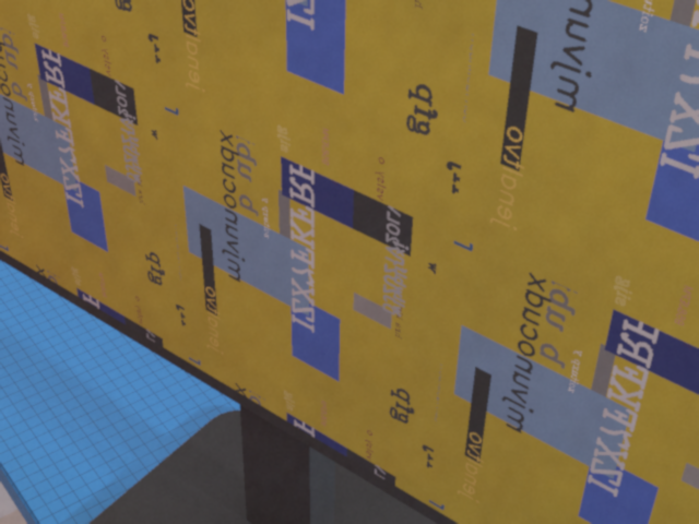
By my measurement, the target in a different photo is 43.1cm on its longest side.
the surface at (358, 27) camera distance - 47.4cm
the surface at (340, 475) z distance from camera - 80.6cm
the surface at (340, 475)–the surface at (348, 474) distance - 0.6cm
